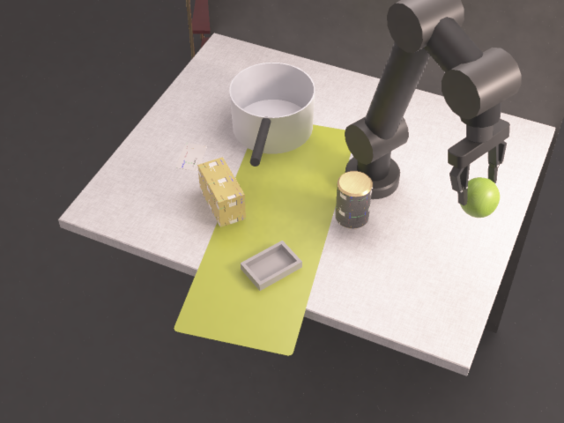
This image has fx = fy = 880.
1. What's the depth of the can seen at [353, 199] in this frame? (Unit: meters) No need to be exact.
1.8
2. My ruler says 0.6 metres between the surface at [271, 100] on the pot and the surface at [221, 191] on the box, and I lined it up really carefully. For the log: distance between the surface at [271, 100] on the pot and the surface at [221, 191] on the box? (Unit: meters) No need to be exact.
0.6
